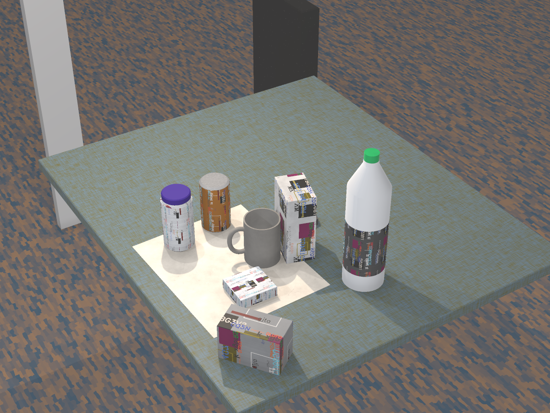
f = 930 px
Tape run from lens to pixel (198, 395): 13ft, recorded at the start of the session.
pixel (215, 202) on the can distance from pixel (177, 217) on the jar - 0.5ft
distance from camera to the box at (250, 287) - 8.5ft
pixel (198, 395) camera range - 13ft
